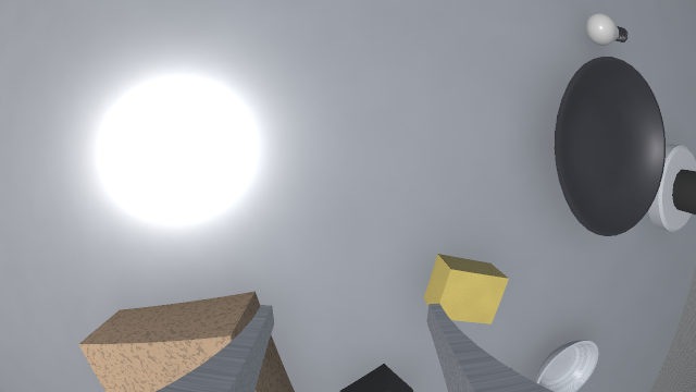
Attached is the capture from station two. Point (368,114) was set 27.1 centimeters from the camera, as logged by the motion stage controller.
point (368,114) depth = 27.1 centimeters
